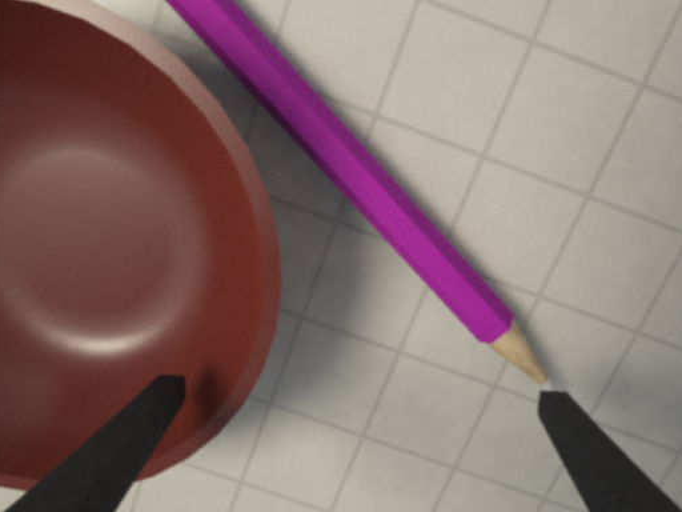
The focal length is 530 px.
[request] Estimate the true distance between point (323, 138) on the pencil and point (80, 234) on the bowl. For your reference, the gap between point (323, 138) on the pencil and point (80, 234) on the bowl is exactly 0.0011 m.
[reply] It looks closer to 0.06 m, so I'd double-check that 0.0011 m.
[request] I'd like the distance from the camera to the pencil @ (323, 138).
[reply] 0.1 m.
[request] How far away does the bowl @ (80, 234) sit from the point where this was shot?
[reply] 0.11 m.
